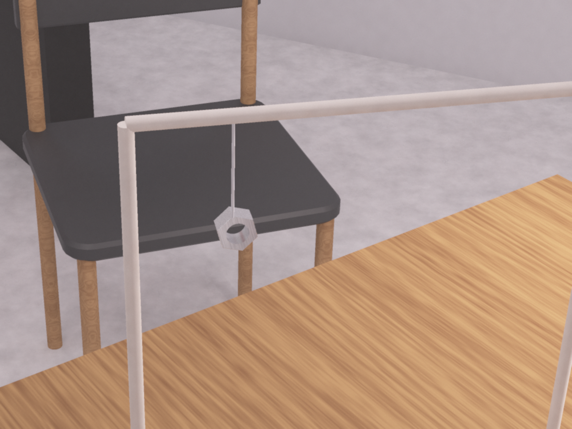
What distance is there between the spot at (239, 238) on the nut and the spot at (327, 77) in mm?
Approx. 2613 millimetres.
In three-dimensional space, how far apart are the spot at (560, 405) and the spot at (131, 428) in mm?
Approx. 350 millimetres.
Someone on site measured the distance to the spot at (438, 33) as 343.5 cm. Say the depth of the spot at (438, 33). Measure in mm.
3435 millimetres.
